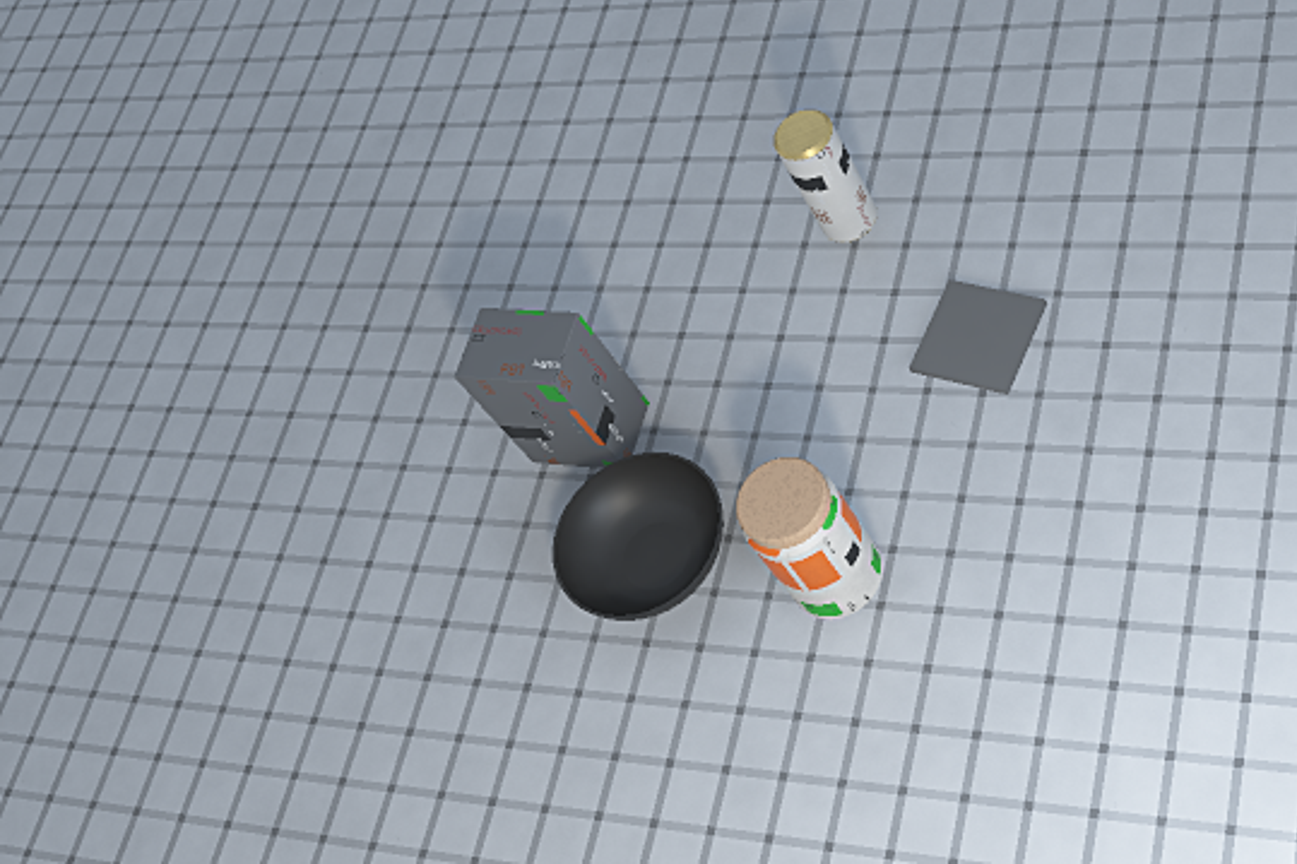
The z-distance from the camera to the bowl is 5.6 ft.
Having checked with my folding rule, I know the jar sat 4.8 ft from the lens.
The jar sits 4.8 ft from the camera.
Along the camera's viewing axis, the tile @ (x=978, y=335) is 5.4 ft out.
